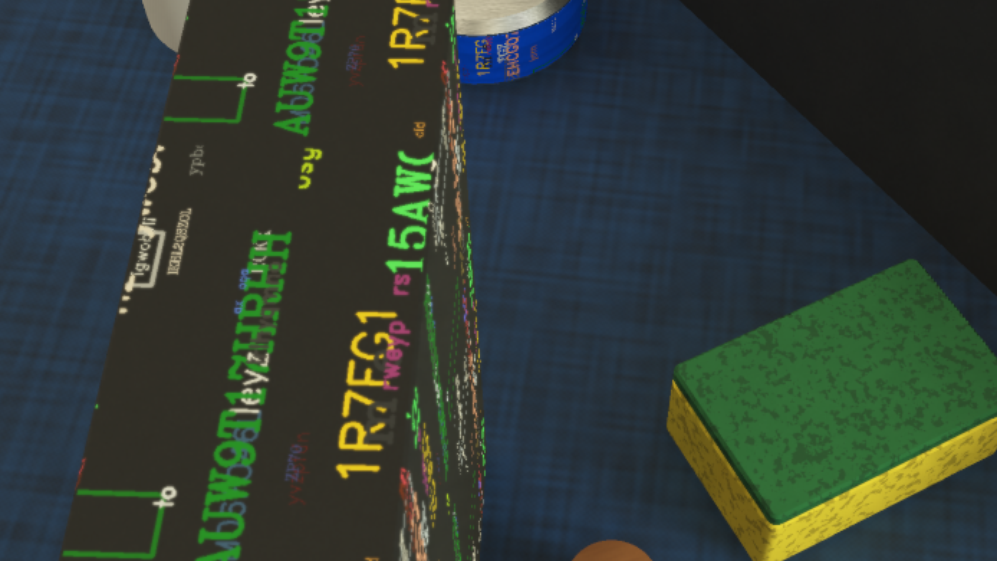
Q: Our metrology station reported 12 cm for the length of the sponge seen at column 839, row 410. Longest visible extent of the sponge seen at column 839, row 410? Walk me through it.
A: Real size = 12.0 cm, as given
So the length is 12.0 cm.
